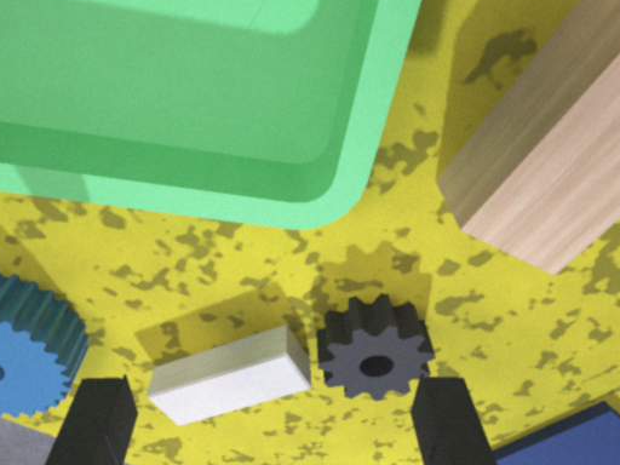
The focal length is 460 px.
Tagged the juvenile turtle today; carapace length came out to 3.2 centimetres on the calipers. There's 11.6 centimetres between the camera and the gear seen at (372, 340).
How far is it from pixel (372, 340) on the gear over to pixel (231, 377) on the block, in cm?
about 4 cm
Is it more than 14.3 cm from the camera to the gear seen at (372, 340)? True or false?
false
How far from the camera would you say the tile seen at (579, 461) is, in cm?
about 16.9 cm
